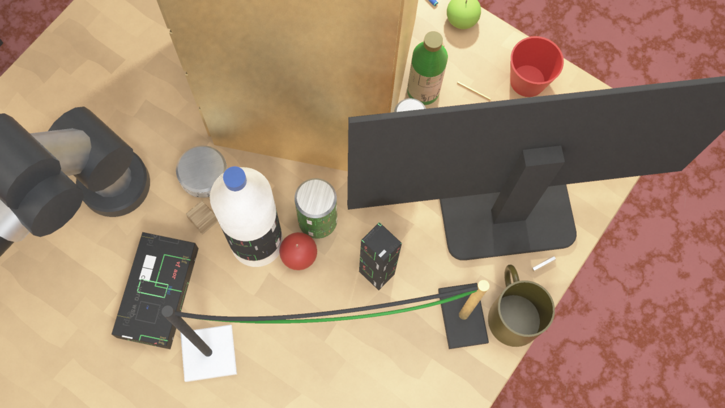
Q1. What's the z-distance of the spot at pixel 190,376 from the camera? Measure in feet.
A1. ~4.4 ft

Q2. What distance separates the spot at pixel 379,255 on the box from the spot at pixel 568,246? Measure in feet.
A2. ~1.2 ft

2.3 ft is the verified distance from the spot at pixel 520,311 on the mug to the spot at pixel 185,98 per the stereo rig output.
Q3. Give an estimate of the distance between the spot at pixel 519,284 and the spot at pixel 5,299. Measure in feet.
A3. ~2.8 ft

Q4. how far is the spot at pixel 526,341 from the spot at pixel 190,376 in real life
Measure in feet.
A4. ~1.8 ft

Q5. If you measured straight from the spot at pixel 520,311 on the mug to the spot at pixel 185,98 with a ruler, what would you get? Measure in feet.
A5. 2.3 ft

